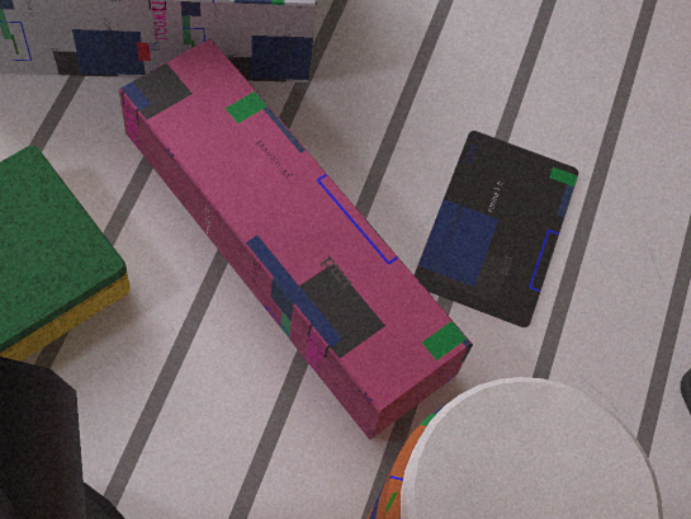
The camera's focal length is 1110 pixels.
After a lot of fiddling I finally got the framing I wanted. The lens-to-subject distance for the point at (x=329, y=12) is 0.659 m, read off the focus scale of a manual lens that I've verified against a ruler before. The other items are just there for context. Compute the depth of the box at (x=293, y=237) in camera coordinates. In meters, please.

About 0.543 m

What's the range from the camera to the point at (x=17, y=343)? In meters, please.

About 0.531 m

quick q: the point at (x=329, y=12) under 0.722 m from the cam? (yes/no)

Yes

